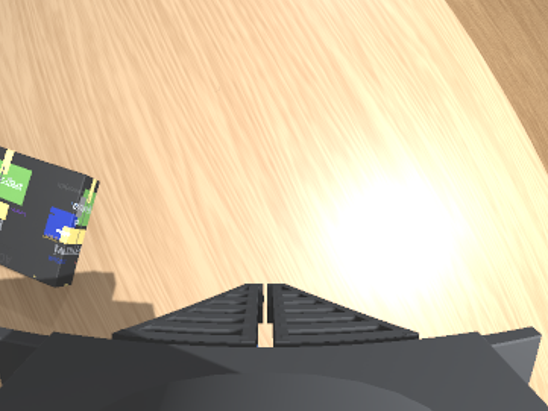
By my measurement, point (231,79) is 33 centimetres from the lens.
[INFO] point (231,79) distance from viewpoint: 33 centimetres
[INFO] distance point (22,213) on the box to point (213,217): 14 centimetres
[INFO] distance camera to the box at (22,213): 28 centimetres
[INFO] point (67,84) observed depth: 32 centimetres
